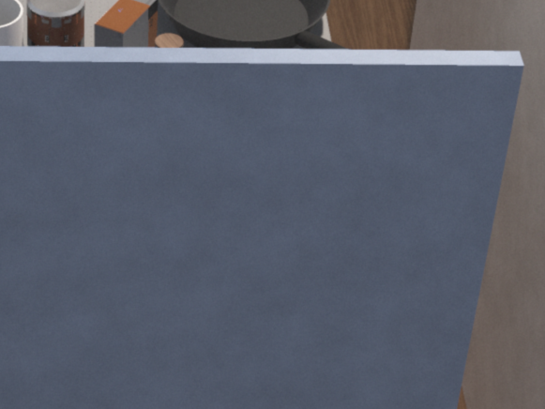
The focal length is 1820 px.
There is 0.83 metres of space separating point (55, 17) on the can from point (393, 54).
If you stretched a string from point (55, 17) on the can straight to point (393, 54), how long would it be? 0.83 metres
